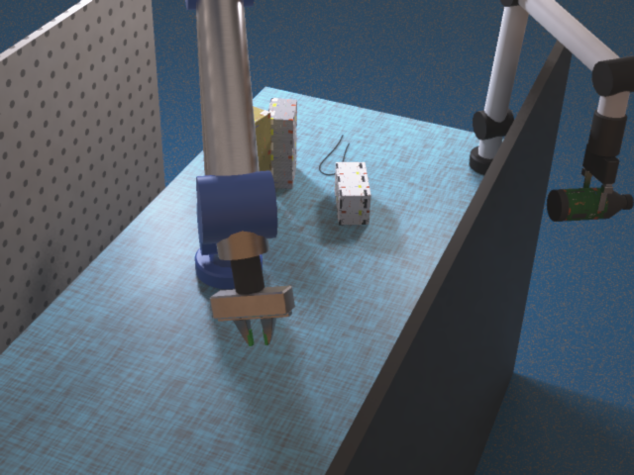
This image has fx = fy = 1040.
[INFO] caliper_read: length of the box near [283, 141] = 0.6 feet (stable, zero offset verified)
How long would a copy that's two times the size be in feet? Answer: 1.2 feet
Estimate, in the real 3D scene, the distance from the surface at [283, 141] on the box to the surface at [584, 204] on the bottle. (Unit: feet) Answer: about 2 feet
